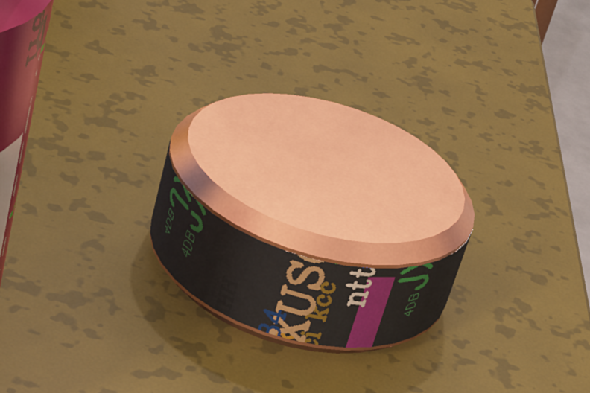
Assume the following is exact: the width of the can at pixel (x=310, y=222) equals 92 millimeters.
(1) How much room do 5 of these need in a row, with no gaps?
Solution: 460 millimeters
